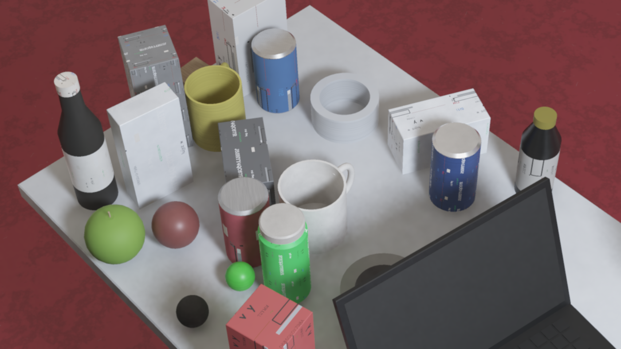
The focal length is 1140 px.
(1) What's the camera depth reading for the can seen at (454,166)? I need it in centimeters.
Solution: ~152 centimeters
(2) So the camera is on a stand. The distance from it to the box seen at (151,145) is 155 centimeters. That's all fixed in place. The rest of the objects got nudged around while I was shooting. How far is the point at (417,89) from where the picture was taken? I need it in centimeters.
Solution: ~176 centimeters
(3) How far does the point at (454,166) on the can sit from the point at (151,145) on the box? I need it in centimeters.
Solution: ~41 centimeters
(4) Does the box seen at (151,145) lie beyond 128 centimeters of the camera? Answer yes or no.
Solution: yes
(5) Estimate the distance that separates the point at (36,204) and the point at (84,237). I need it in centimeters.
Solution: ~15 centimeters
